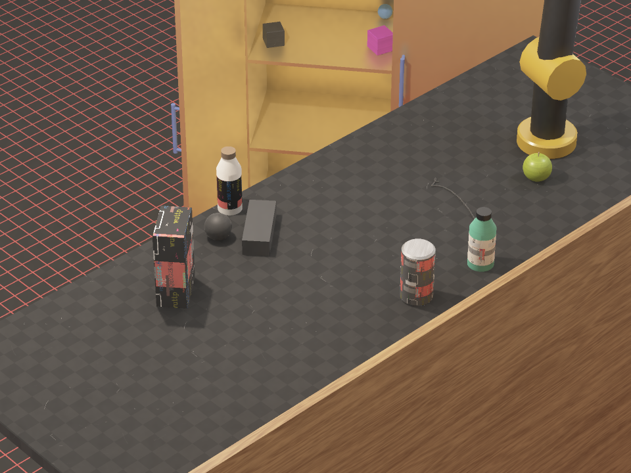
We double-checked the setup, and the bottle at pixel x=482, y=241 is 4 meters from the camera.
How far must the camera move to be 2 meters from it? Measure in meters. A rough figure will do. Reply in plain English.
That comes to 2 meters.

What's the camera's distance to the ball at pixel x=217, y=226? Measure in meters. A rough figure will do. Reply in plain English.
4.1 meters from the camera.

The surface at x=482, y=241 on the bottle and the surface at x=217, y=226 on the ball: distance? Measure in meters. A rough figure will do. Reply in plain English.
I get 0.5 meters.

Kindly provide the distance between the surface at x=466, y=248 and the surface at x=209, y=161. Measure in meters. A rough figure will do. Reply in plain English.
1.2 meters

